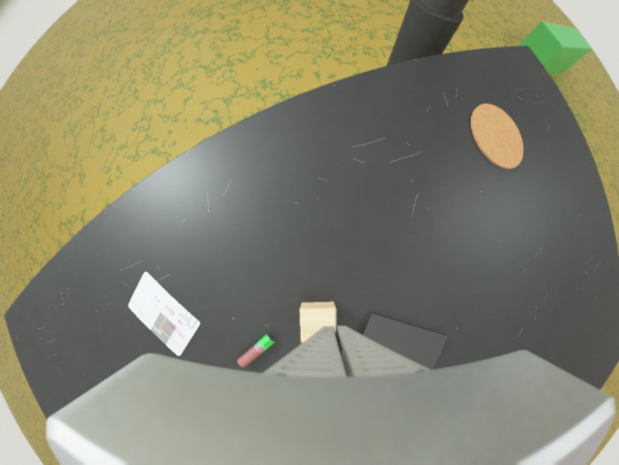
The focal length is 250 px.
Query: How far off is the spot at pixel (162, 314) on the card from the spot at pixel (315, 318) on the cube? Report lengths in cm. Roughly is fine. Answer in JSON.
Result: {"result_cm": 17}
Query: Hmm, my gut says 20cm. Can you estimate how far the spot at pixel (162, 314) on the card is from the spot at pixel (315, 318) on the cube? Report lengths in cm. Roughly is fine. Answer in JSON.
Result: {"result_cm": 17}
